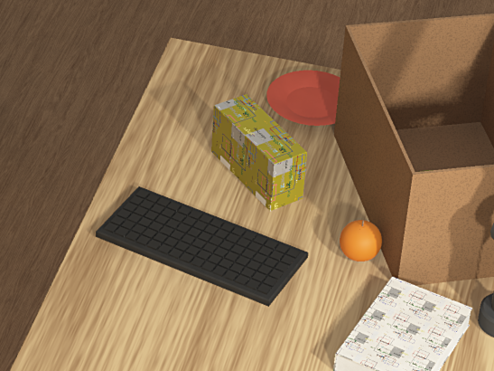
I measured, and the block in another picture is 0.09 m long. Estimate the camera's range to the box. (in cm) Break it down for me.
Real span ≈ 20.1 cm
Edge pixels: (214, 107), (302, 196)
Span in the image = √((302 - 214)² + (196 - 107)²) = 125 px
Focal length ≈ 1930 px
Depth = focal length × real span / span in the image = 1930 × 20.1 / 125 = 310.3 cm
